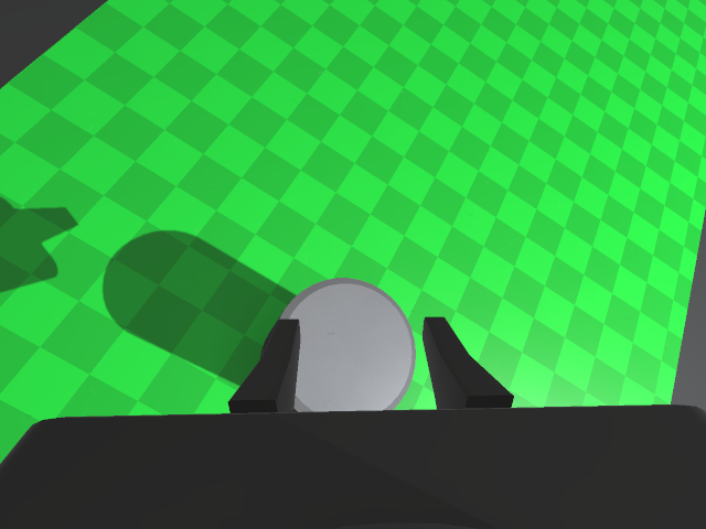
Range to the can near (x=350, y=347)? 19.7 cm.
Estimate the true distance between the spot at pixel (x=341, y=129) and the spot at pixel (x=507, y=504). 33.9 cm or so.
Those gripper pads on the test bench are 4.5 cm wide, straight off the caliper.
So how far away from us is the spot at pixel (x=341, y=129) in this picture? It's about 36.1 cm away.
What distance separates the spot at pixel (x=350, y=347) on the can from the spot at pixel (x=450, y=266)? Estimated: 18.2 cm.
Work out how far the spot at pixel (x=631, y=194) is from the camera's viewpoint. 43.8 cm, roughly.
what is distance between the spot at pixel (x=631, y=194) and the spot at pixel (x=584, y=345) It comes to 19 cm.
